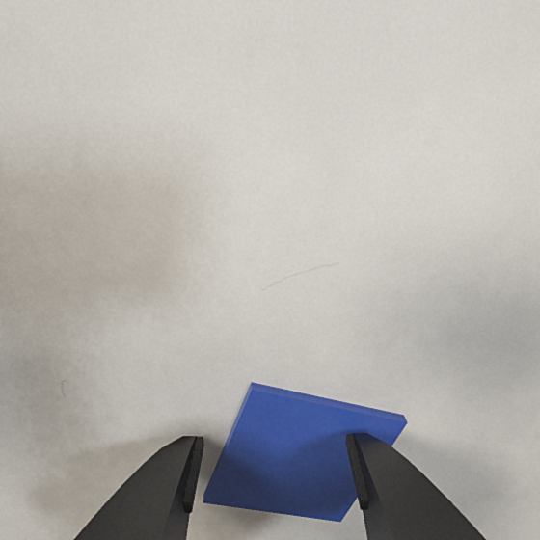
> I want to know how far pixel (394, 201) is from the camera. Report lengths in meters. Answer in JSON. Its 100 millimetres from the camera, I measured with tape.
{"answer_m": 0.1}
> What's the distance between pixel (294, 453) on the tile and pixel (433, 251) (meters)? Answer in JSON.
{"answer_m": 0.083}
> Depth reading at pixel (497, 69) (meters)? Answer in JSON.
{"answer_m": 0.088}
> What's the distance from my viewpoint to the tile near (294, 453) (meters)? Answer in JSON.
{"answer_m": 0.134}
